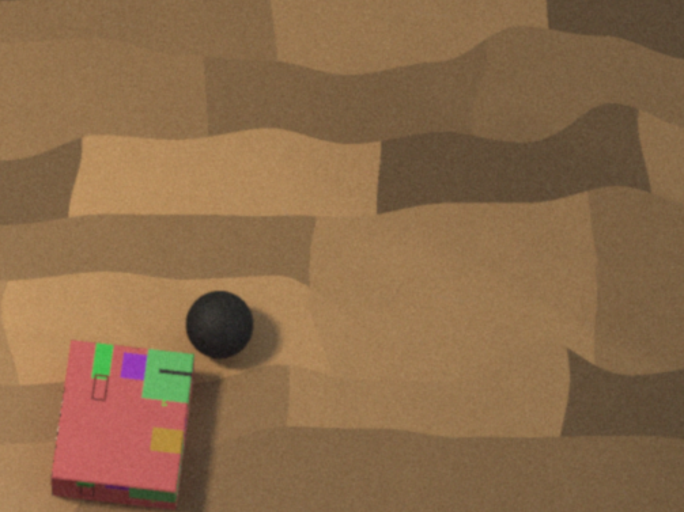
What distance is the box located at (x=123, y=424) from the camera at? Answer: 255 cm
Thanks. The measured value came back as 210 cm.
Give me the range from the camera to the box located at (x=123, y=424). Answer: 210 cm
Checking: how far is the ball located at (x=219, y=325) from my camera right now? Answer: 211 cm
